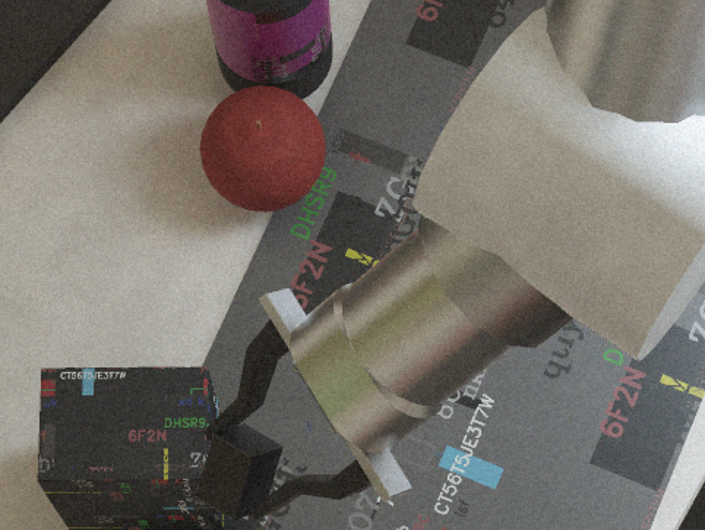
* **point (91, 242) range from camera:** 1.59 meters
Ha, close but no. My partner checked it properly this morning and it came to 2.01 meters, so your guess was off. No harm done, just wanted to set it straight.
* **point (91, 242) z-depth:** 2.01 meters
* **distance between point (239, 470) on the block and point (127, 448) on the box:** 0.25 meters
